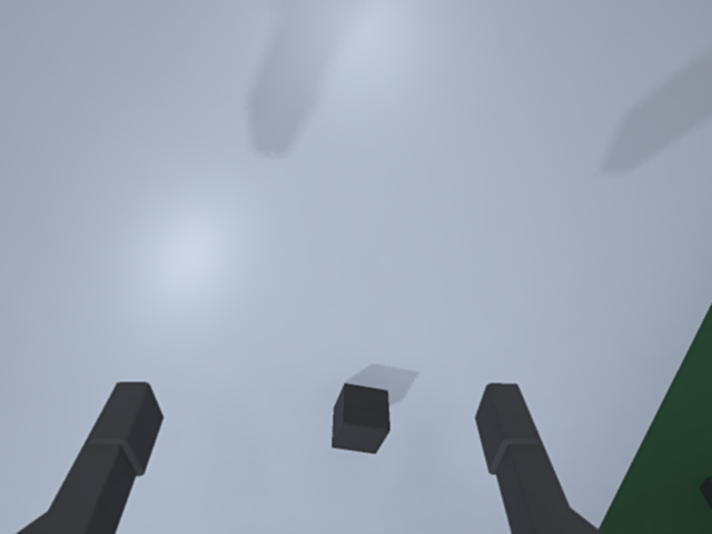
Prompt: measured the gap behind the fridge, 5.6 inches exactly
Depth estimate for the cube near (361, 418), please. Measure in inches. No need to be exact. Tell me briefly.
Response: 9 inches, roughly.

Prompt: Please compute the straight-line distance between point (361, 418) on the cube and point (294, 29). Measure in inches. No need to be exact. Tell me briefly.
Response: Around 7 inches.

